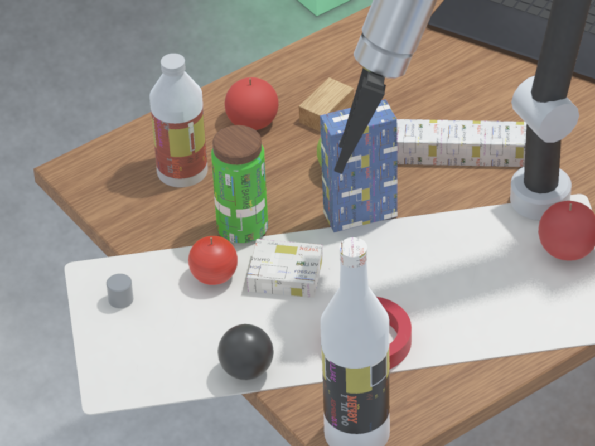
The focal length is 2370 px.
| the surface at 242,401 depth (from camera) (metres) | 3.7 |
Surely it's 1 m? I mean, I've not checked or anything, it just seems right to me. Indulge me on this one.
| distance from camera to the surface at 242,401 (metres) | 3.7 |
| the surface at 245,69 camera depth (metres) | 3.2 |
